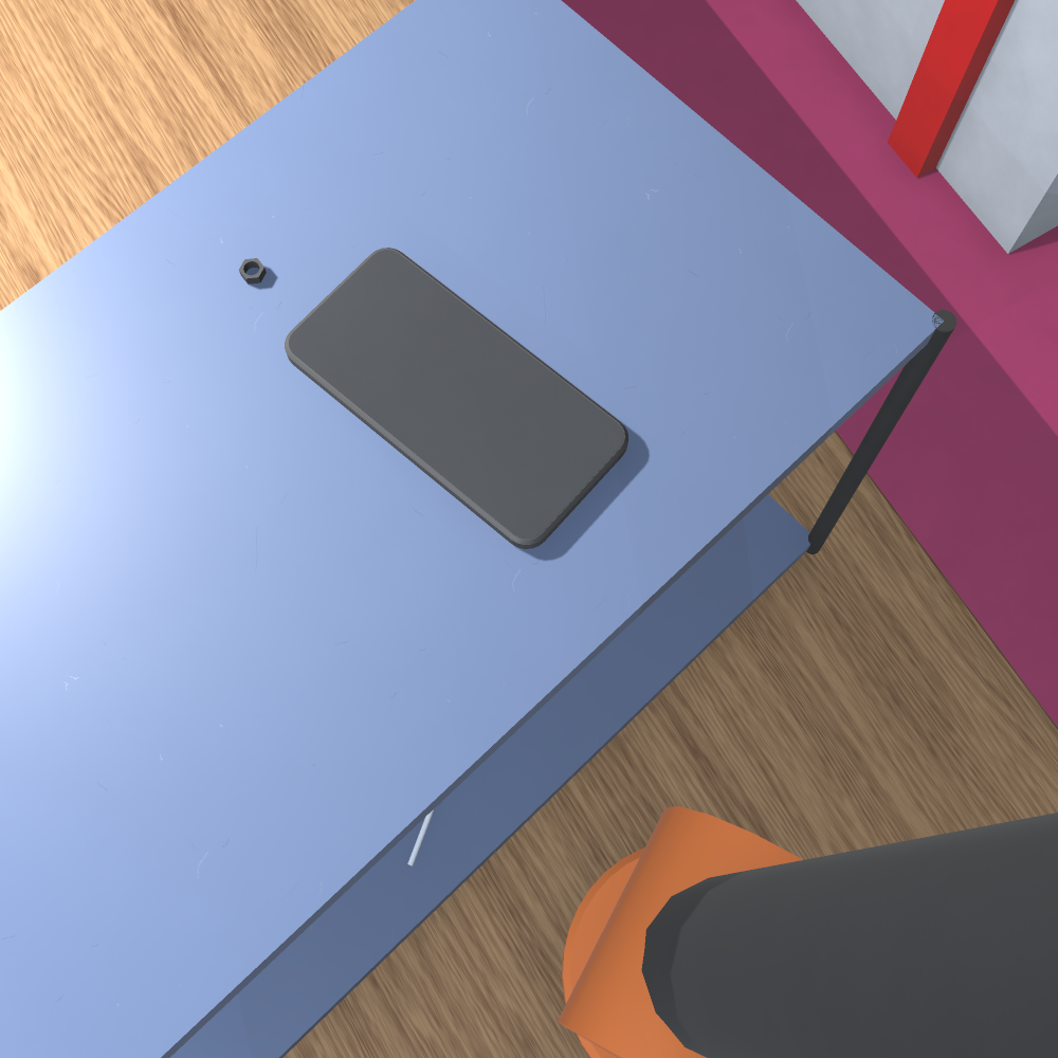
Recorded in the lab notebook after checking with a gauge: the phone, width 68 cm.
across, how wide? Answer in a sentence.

Roughly 68 millimeters. The 68 cm figure must have the wrong number or unit.

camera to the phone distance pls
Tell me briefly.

Around 564 millimeters.

